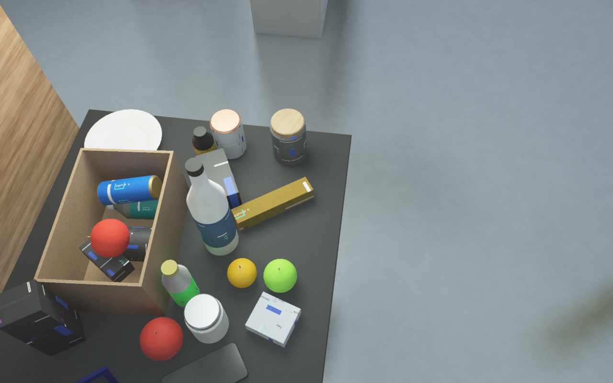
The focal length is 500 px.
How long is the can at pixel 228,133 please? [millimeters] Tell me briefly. Somewhere around 123 mm.
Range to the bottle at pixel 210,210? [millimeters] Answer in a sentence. The depth is 953 mm.
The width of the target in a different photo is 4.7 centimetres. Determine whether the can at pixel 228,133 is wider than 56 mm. yes
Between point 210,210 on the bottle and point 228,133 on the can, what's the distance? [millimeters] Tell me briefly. About 268 mm, straight-line.
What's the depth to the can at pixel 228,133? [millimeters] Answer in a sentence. That's 1160 mm.
